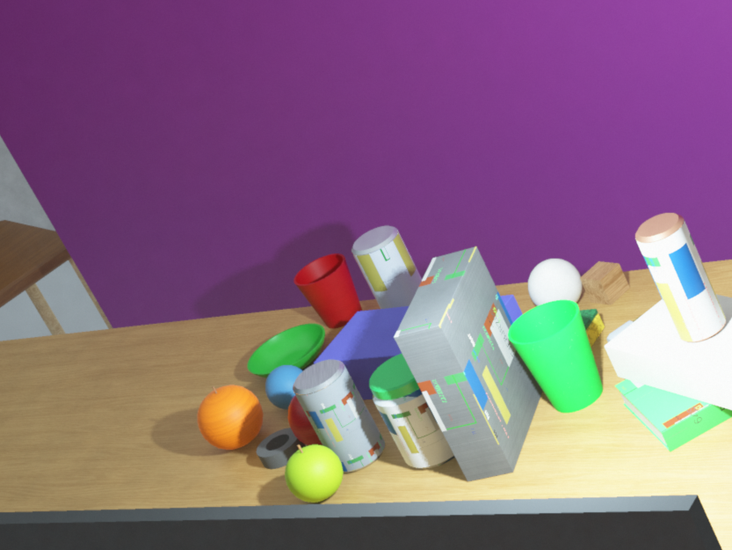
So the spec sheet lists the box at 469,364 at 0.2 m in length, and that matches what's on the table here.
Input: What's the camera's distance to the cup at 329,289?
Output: The depth is 2.23 m.
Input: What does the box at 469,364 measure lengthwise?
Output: 0.2 m end to end.
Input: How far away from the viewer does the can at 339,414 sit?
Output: It's 1.91 m away.
